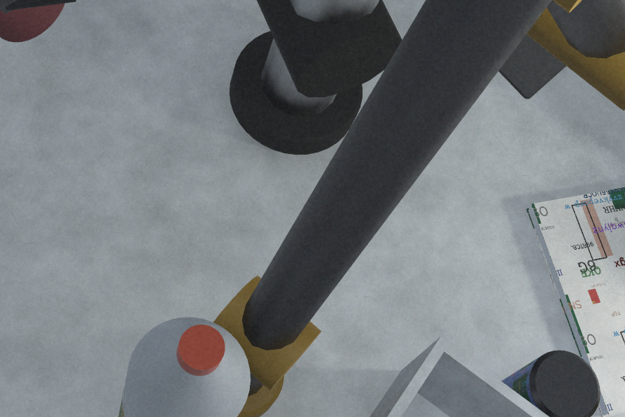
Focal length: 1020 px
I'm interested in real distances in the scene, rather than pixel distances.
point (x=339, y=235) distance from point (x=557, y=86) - 637 millimetres
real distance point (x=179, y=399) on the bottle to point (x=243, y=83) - 455 millimetres
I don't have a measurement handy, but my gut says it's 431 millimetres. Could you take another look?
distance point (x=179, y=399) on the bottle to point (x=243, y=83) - 455 millimetres
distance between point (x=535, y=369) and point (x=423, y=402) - 134 millimetres
